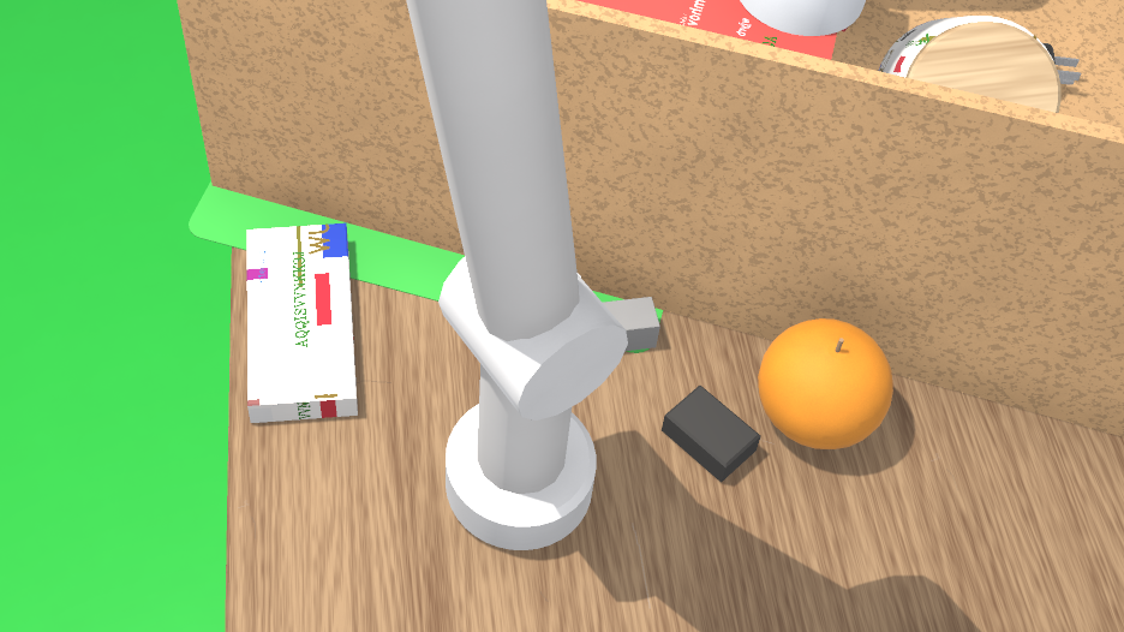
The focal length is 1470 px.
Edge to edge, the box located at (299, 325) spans 6cm.
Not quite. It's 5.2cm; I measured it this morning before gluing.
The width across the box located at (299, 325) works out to 5.2cm.
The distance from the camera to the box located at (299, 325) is 73.4cm.
